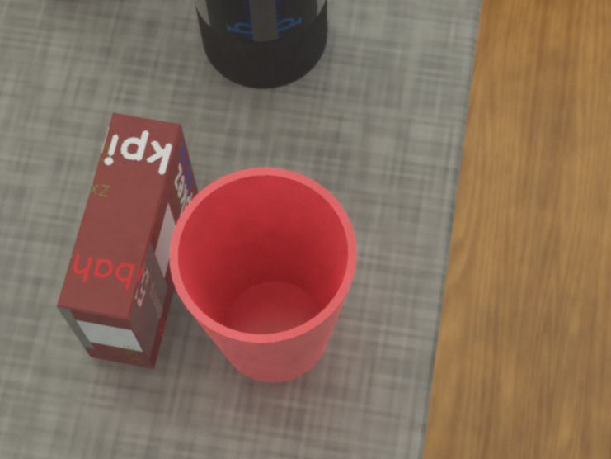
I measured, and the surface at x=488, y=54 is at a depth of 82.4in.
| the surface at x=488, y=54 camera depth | 82.4in |
